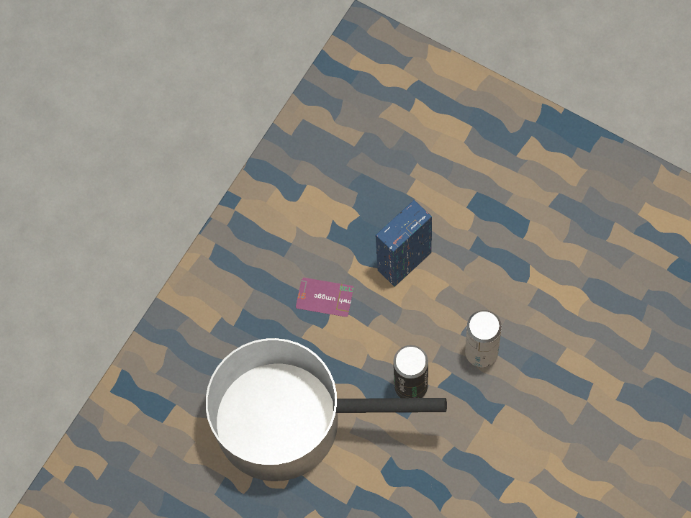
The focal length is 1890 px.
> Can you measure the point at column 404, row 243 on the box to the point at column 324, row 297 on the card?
0.2 meters.
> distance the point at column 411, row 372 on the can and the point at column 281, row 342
0.2 meters.
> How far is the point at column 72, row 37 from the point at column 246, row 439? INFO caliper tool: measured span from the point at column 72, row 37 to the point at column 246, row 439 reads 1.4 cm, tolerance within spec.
About 1.4 meters, going by the photo. Is 1.4 cm a typo?
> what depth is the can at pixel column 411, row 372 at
2.9 meters.
